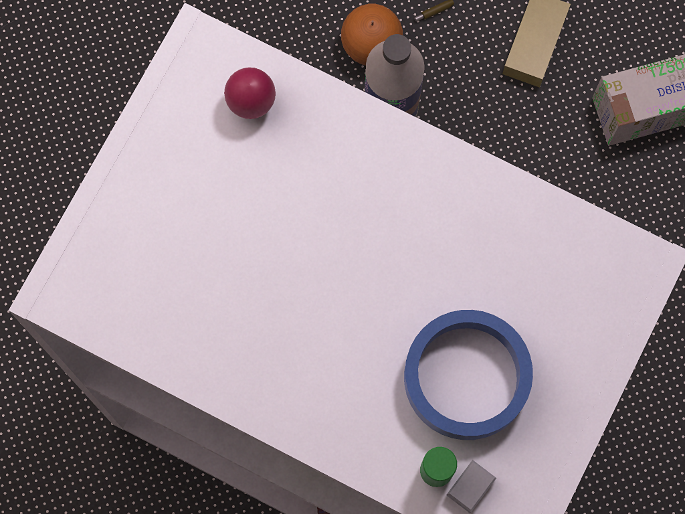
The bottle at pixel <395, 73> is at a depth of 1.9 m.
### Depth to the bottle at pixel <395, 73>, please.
1.9 m.

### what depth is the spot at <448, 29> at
2.09 m.

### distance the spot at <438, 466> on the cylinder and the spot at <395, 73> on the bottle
0.72 m.

